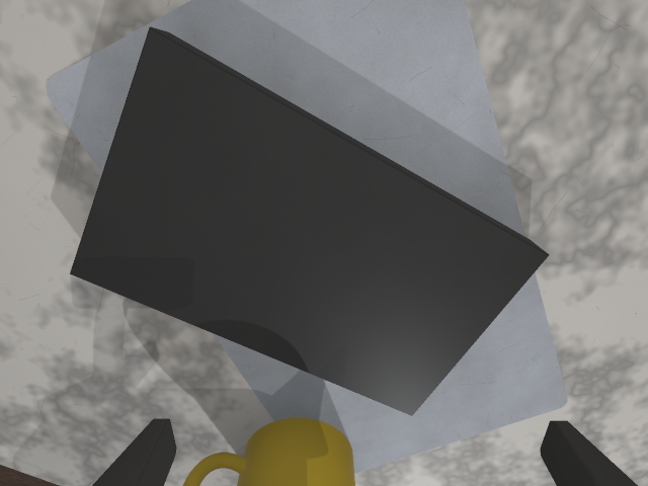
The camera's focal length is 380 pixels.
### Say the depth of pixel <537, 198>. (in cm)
Around 22 centimetres.

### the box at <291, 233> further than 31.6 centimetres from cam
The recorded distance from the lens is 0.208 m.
no

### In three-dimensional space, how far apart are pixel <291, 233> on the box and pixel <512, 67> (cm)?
It comes to 14.5 centimetres.

